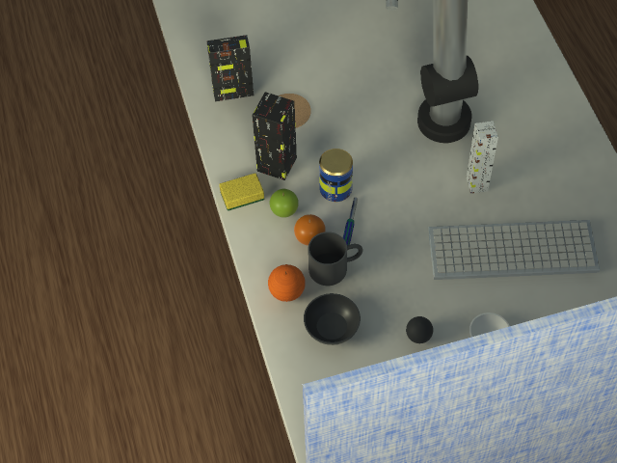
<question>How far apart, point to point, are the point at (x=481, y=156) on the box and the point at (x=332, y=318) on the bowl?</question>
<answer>Estimated: 1.6 feet.</answer>
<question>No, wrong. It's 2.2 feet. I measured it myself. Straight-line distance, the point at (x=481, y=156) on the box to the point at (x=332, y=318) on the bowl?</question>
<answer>I get 2.2 feet.</answer>
